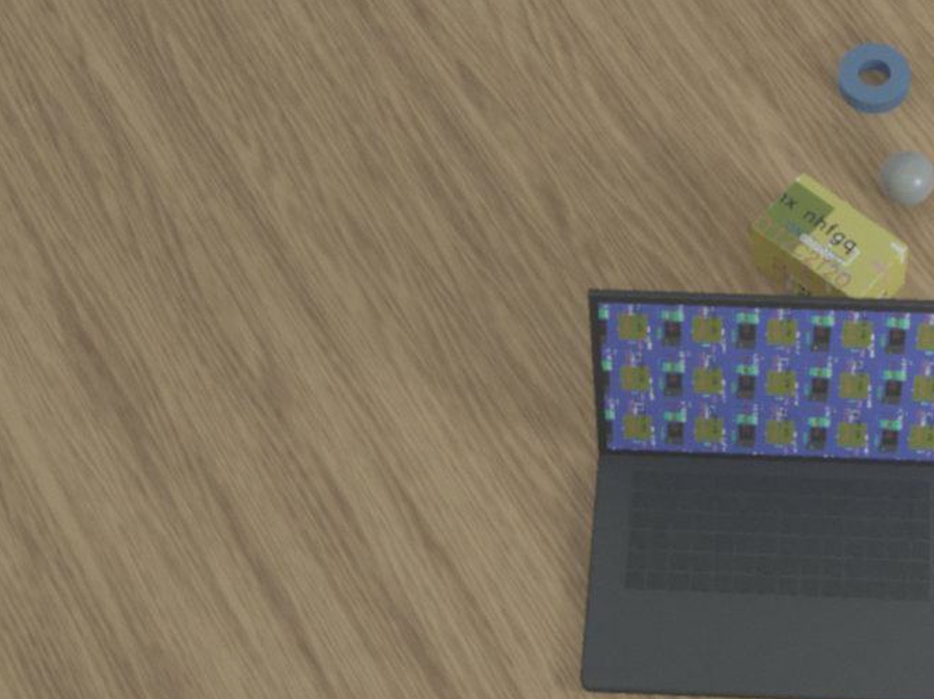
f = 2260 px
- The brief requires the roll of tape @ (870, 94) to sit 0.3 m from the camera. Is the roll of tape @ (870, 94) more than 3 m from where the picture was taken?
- no
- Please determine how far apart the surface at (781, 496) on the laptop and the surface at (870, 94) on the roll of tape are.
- 0.4 m
